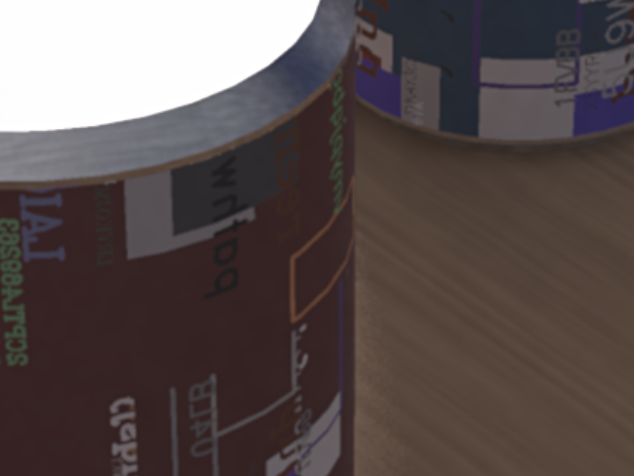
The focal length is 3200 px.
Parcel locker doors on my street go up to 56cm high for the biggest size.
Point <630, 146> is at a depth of 55.3cm.
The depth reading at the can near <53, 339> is 35.1cm.
